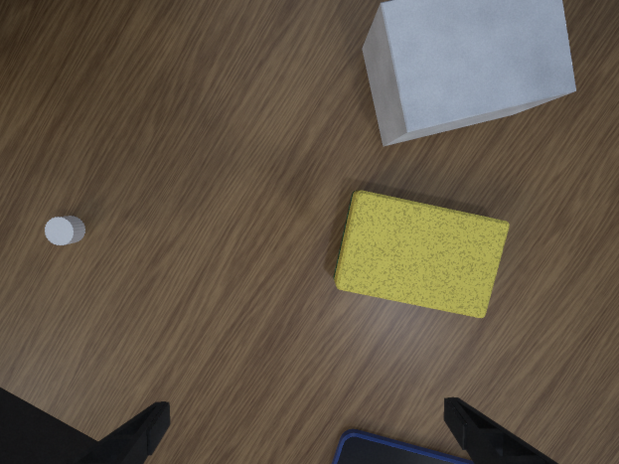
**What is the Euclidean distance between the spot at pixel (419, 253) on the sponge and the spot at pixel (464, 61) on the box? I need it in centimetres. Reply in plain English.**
Straight-line distance, the spot at pixel (419, 253) on the sponge to the spot at pixel (464, 61) on the box: 11.9 cm.

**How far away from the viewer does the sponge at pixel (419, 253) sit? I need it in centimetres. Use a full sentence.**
The distance from the camera to the sponge at pixel (419, 253) is 25.1 cm.

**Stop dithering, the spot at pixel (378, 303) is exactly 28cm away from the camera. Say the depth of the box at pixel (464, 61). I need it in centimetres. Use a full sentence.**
The camera depth at the box at pixel (464, 61) is 20 cm.

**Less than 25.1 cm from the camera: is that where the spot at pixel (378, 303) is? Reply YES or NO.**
NO

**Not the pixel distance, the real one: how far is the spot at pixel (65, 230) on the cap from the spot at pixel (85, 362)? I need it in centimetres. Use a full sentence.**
A straight line from the spot at pixel (65, 230) on the cap to the spot at pixel (85, 362) would be 10.4 cm long.

